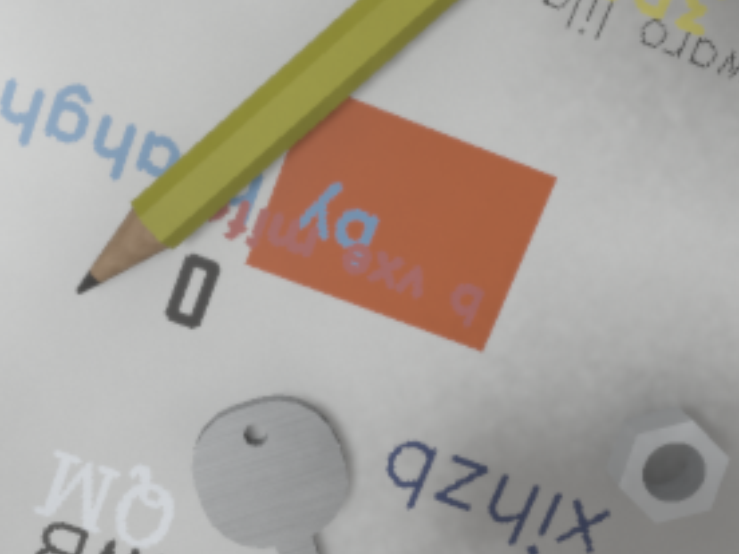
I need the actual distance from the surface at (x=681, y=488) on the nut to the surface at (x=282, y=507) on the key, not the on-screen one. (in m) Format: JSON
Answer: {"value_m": 0.067}
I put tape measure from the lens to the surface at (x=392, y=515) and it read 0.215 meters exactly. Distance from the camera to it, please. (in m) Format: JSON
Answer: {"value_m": 0.215}
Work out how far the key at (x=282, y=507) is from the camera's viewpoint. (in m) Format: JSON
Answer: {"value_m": 0.209}
